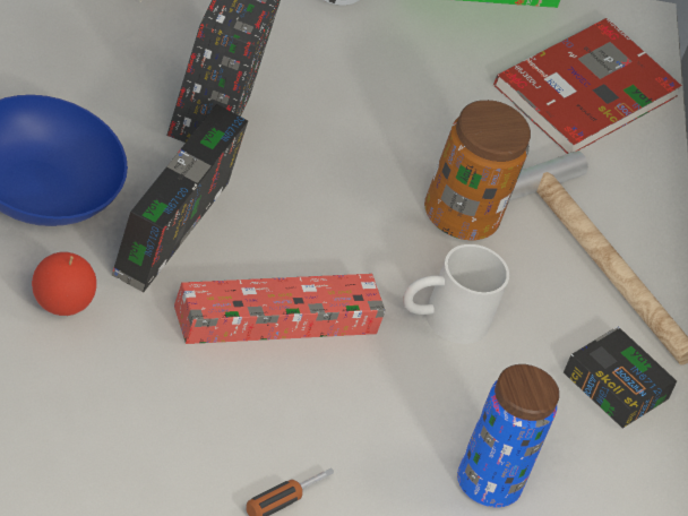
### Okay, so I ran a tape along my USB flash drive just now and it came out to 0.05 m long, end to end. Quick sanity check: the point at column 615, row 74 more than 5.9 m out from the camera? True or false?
False

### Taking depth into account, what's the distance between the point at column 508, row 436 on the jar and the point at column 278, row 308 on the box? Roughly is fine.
Around 0.3 m

